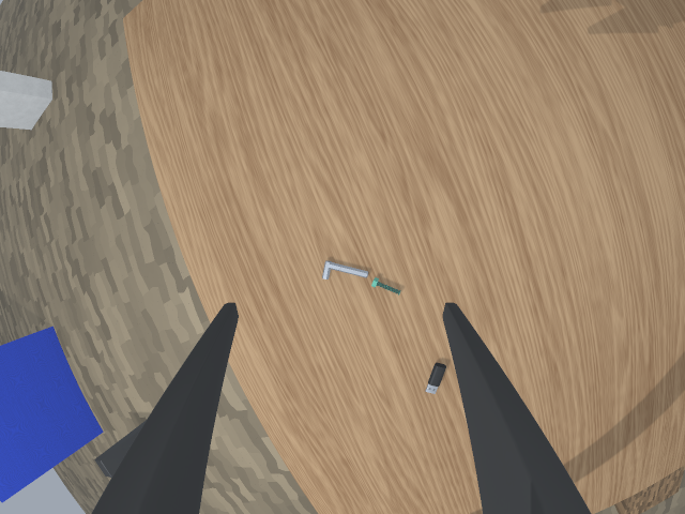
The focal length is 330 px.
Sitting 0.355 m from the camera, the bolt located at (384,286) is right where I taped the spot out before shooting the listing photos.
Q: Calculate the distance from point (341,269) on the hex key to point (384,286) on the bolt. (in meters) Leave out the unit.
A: 0.05
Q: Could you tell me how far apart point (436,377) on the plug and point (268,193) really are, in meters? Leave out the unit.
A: 0.286
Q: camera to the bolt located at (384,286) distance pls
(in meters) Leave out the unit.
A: 0.355
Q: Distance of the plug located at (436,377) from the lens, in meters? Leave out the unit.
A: 0.353
